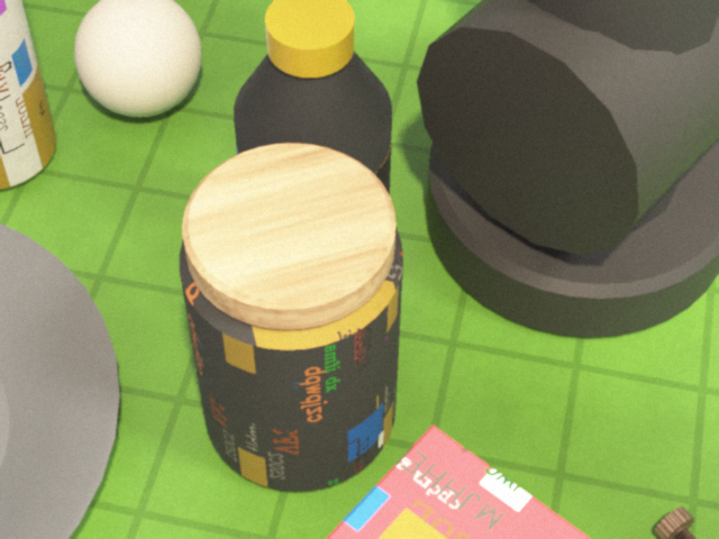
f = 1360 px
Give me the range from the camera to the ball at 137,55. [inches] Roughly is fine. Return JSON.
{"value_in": 23}
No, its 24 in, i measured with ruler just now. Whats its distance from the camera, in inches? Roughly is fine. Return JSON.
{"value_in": 24}
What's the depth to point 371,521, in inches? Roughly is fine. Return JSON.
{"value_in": 12}
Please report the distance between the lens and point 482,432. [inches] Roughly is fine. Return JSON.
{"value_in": 22}
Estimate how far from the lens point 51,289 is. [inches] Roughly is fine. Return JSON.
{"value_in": 22}
